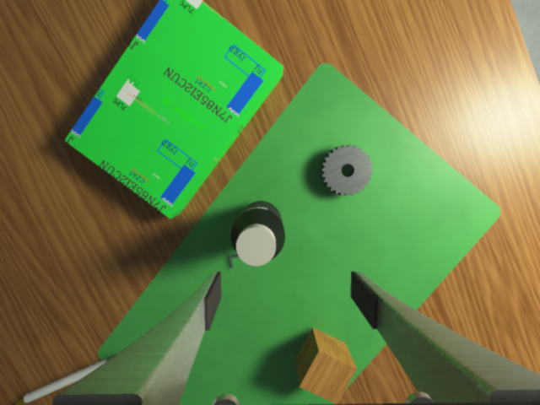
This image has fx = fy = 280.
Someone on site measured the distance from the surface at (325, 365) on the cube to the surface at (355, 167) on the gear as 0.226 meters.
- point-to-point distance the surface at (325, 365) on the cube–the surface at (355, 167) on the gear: 0.226 meters
